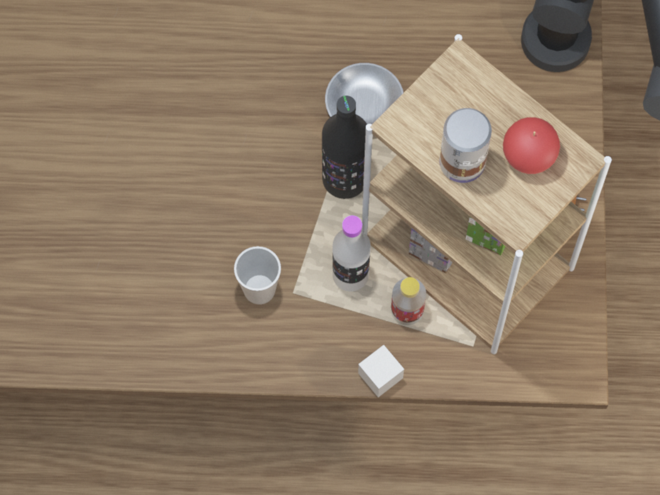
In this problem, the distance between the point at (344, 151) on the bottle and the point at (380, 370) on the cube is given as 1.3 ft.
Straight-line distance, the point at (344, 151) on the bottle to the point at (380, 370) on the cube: 1.3 ft.
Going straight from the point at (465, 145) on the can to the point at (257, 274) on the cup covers 2.4 ft.
